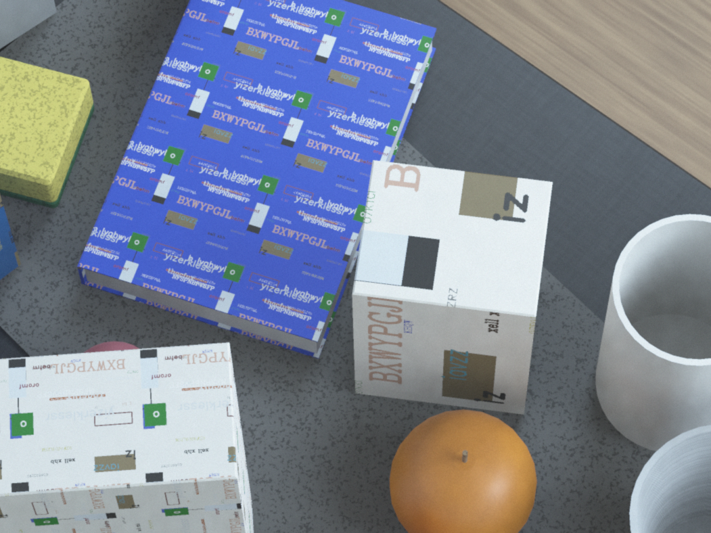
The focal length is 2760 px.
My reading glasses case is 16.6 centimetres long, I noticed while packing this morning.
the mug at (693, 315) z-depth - 136.2 centimetres.
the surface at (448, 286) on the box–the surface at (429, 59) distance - 21.9 centimetres.
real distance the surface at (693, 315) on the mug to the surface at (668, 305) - 1.5 centimetres.
